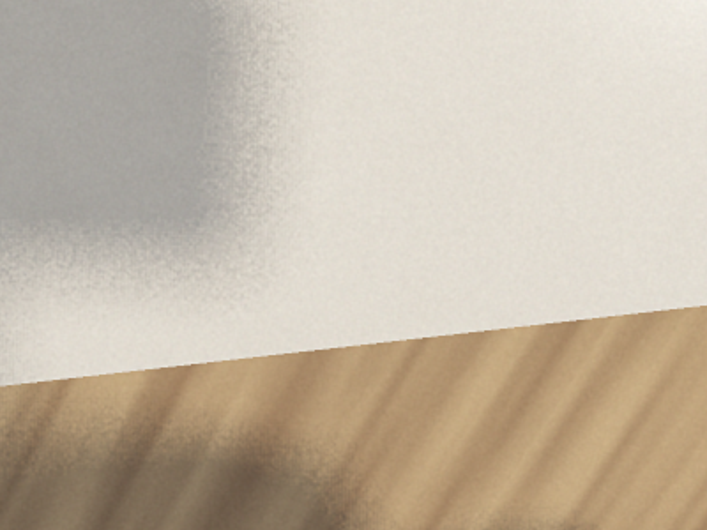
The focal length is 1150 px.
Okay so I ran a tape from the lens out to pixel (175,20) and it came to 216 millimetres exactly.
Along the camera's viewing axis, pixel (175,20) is 216 millimetres out.
